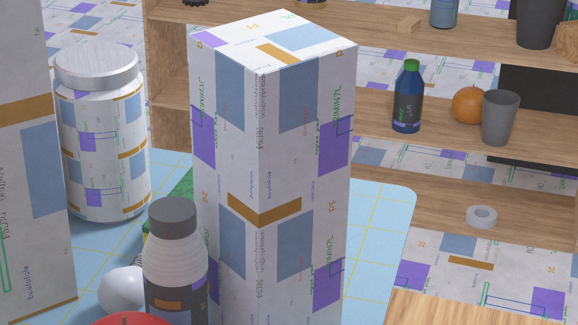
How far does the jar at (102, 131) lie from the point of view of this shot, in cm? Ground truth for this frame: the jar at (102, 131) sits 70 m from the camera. That 70 m doesn't fit this picture. I'd estimate 70 cm.
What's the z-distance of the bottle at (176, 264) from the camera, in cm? around 57 cm
